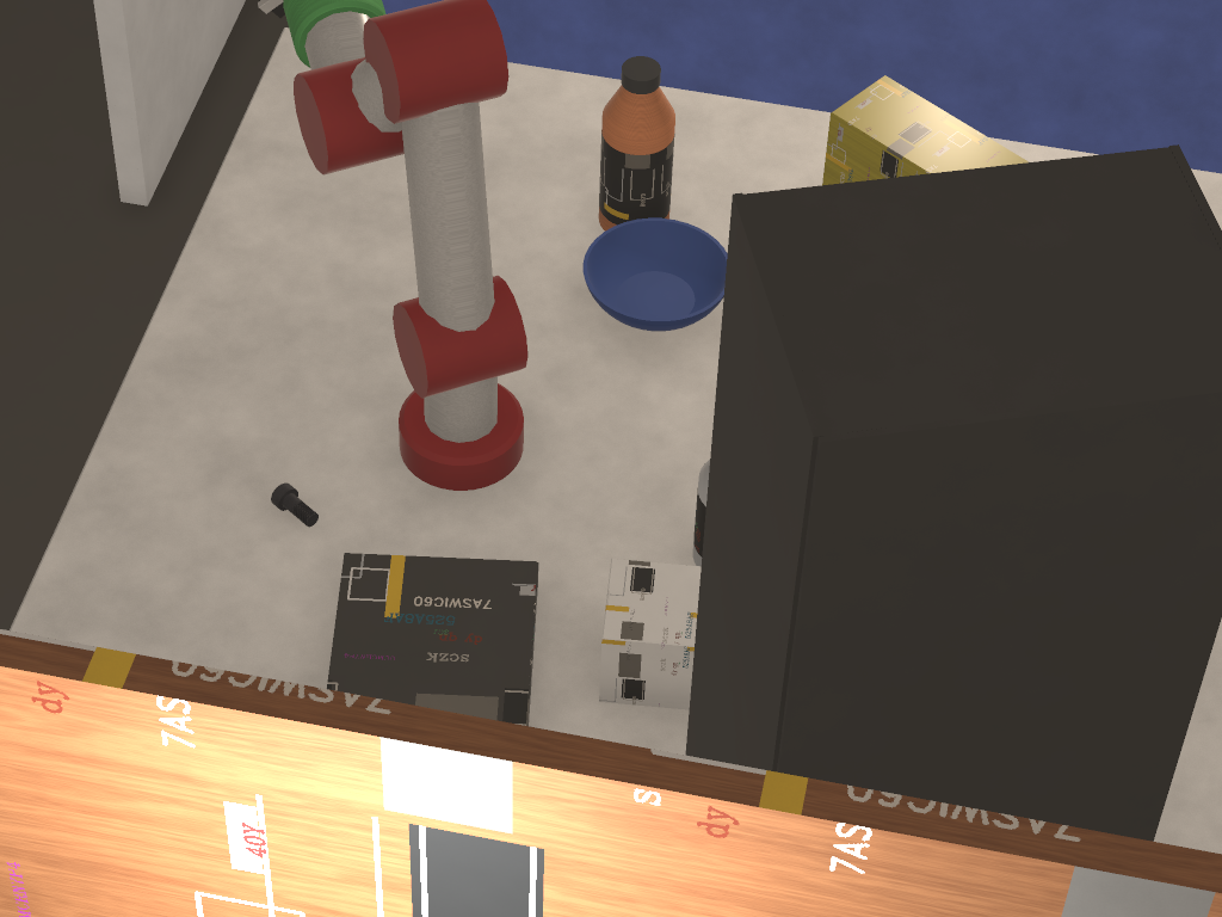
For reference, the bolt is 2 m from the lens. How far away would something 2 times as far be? 4 m
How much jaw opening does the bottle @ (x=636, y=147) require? ~0.06 m
